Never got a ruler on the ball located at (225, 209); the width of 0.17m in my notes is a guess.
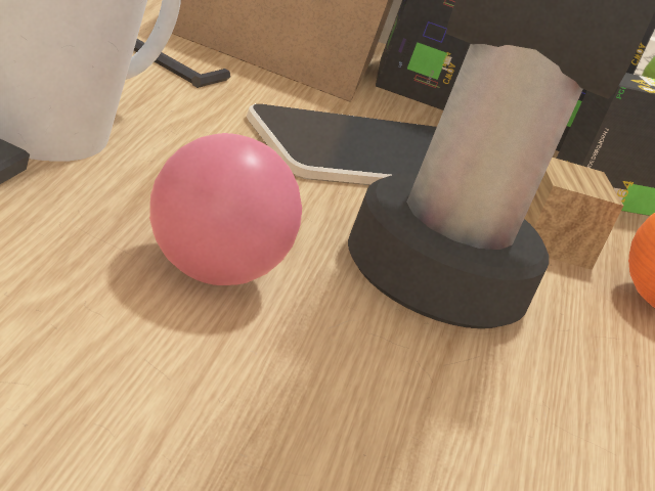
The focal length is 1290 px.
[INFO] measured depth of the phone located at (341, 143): 0.745m
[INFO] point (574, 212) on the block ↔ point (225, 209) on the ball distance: 0.25m
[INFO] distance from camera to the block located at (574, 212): 0.709m
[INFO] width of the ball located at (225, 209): 0.065m
